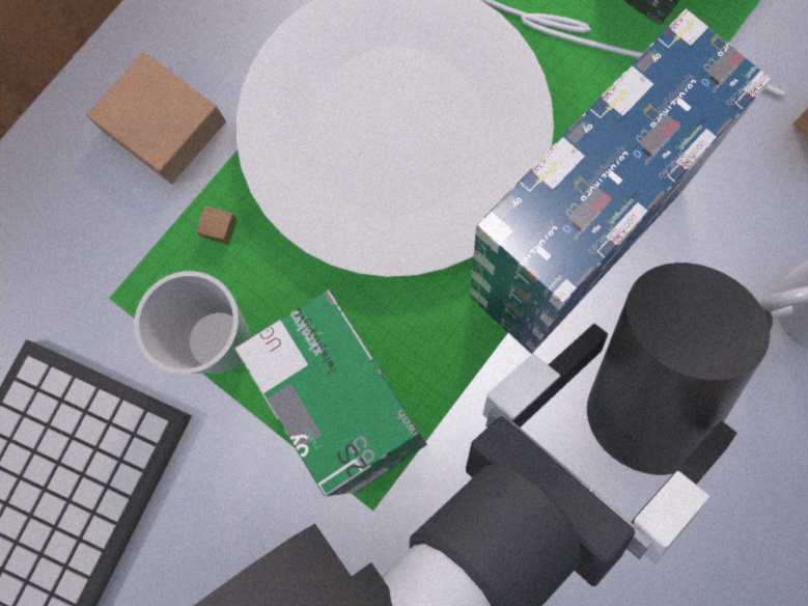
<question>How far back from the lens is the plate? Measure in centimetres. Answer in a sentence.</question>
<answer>I'd say 72.6 centimetres.</answer>
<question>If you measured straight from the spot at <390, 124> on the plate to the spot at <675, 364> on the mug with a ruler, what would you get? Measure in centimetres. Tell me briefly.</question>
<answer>Close to 30.2 centimetres.</answer>
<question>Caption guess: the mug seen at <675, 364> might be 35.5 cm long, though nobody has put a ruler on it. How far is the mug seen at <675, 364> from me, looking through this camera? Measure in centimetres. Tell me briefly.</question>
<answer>53.7 centimetres.</answer>
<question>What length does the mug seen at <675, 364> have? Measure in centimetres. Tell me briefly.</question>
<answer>Maybe 13.8 centimetres.</answer>
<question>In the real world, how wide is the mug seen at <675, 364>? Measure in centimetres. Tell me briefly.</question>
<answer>About 8.1 centimetres.</answer>
